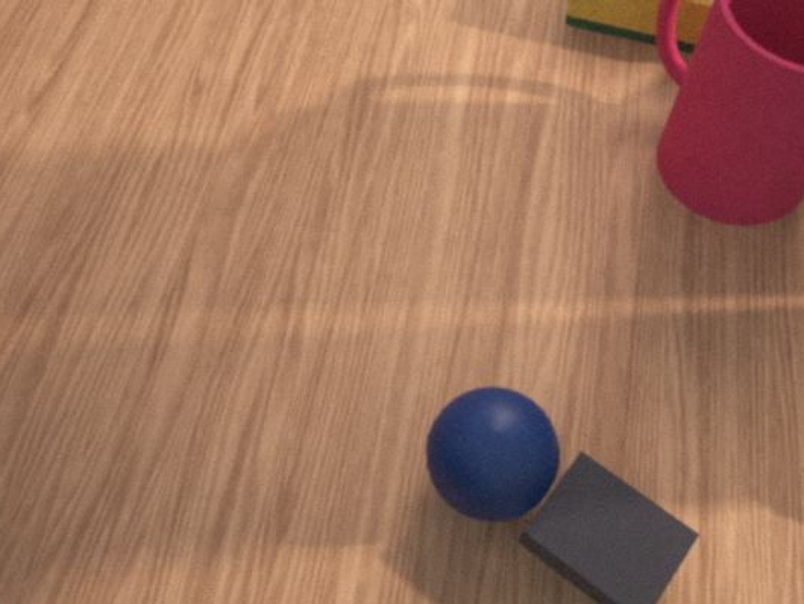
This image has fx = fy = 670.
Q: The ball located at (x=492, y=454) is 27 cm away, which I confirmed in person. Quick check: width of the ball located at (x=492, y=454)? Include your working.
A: Distance ≈ 27.0 cm (from the question)
Opposite edges: (427, 454), (559, 454)
Size in pixels = 559 − 427 = 132 px
Physical size = distance × size in pixels ÷ focal length = 27.0 × 132 ÷ 670 = 5.3 cm
